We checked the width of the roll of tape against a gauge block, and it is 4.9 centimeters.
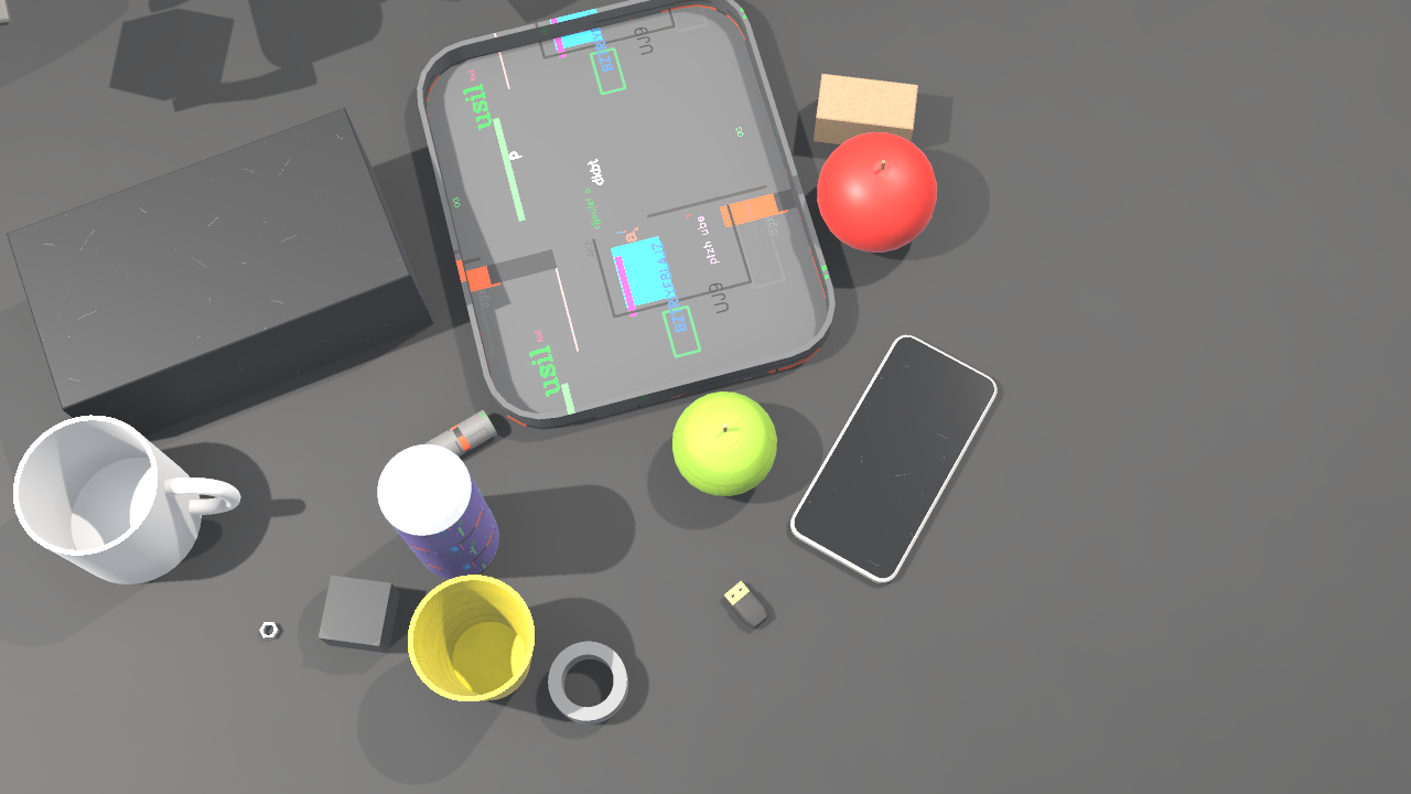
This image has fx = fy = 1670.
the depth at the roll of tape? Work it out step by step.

True size: about 4.9 cm, as given
Endpoints: (559, 653), (616, 710)
Size in the image = sqrt((616 - 559)^2 + (710 - 653)^2) = 81 px
Depth = focal length * true size / size in the image = 1670 * 4.9 / 81 = 101.0 cm
